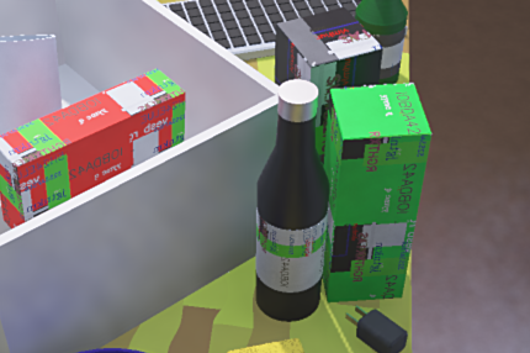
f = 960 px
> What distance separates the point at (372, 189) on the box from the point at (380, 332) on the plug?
Measured point to point, the point at (372, 189) on the box and the point at (380, 332) on the plug are 127 mm apart.
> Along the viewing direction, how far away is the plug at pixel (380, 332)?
The camera sees the plug at pixel (380, 332) at a depth of 831 mm.
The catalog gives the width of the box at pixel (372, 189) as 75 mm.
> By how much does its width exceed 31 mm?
That would be 44 mm.
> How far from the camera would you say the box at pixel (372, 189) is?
The scene depth at the box at pixel (372, 189) is 789 mm.
